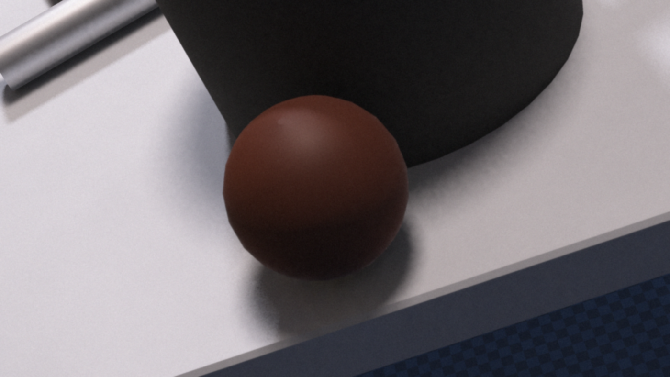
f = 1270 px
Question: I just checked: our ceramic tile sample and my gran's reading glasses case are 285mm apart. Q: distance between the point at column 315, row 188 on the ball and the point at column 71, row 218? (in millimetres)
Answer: roughly 167mm

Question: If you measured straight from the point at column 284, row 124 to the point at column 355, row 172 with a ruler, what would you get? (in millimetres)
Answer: roughly 30mm

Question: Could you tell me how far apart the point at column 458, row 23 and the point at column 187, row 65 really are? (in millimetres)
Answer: roughly 184mm

